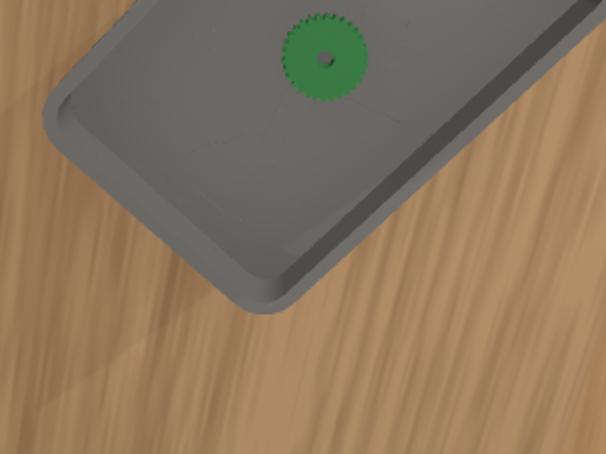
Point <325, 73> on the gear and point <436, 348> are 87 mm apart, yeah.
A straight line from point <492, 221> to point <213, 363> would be 87 mm long.
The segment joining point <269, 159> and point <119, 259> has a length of 50 mm.
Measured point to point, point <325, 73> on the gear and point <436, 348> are 87 mm apart.
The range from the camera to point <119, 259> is 286 mm.
